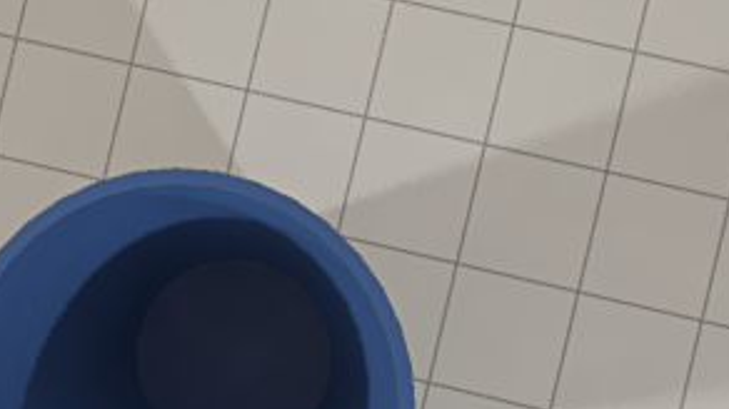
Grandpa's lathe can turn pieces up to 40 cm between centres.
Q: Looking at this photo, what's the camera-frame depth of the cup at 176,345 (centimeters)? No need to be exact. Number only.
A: 30
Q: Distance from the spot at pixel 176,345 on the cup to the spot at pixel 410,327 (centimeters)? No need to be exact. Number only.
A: 7
